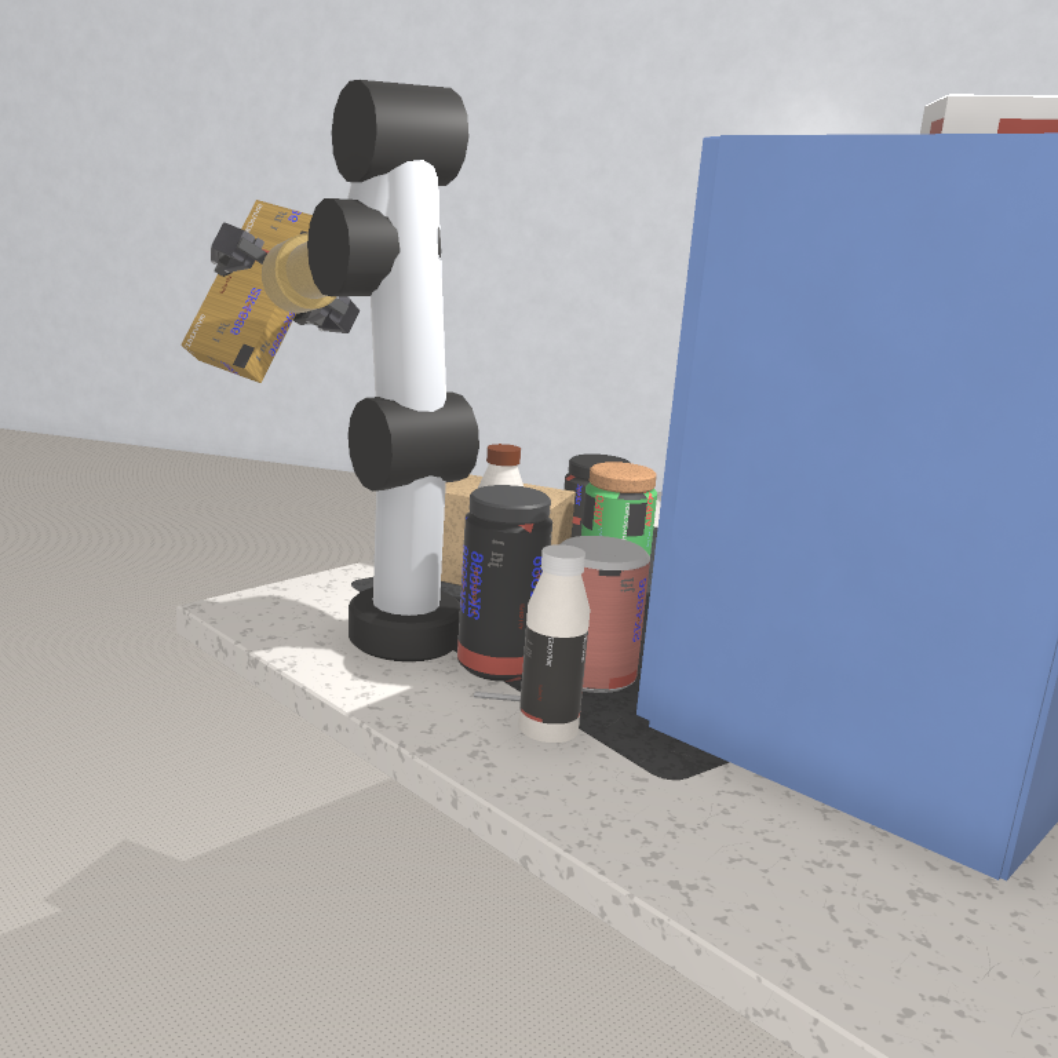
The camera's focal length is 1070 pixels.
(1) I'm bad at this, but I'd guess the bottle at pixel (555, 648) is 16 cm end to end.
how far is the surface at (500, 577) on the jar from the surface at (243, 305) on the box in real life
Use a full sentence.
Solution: Taking depth into account, the surface at (243, 305) on the box and the surface at (500, 577) on the jar are 45 cm apart.
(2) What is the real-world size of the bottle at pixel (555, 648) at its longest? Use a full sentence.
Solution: The true length of the bottle at pixel (555, 648), not its pixel size, is 14 cm.
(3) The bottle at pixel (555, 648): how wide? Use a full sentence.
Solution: The span of the bottle at pixel (555, 648) from edge to edge is 4 cm.
